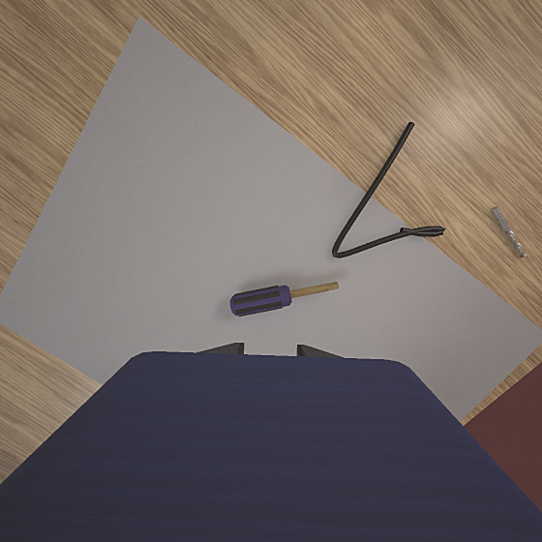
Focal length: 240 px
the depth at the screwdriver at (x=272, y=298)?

0.228 m

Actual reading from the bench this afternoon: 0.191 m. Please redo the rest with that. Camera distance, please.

0.191 m

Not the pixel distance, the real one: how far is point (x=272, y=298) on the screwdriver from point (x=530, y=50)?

0.251 m

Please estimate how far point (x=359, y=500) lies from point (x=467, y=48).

0.263 m

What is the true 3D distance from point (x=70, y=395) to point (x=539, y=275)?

0.429 m

